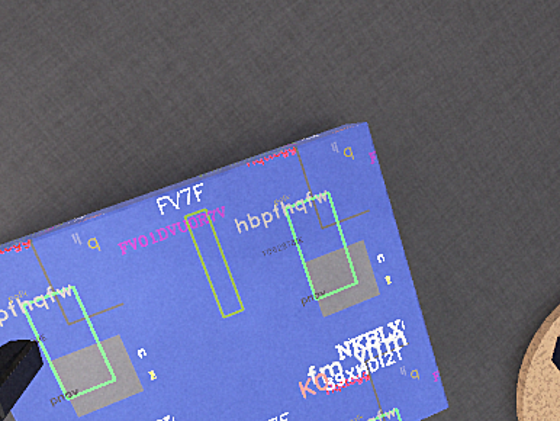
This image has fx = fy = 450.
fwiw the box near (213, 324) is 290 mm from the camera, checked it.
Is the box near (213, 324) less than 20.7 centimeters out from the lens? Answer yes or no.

No.

